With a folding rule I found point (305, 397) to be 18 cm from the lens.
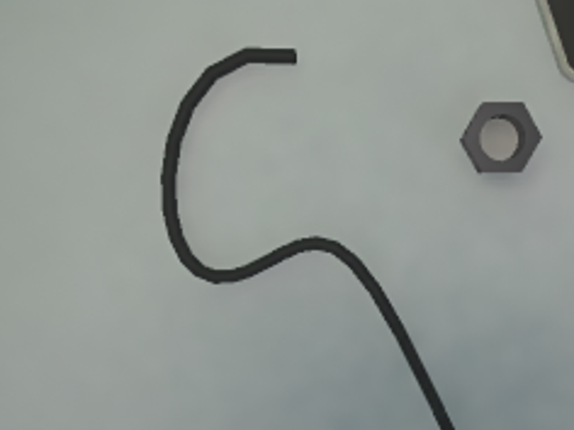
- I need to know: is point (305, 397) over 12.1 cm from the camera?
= yes
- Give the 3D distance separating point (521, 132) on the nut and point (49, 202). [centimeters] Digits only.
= 14.6
